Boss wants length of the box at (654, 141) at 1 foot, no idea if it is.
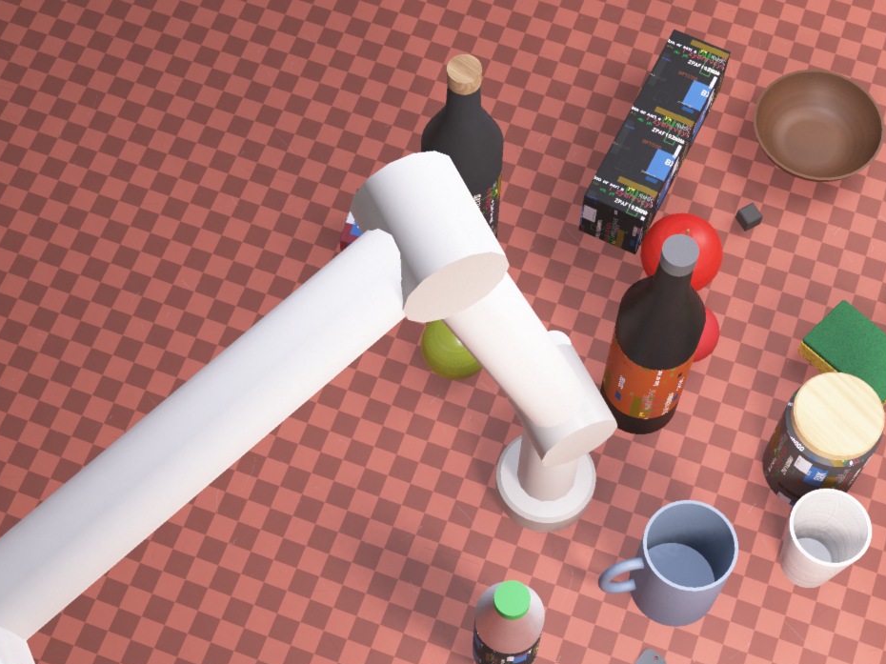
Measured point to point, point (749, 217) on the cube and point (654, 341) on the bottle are 1 foot apart.
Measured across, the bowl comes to 0.4 feet.
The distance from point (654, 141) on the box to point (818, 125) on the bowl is 0.7 feet.
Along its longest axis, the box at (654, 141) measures 0.8 feet.
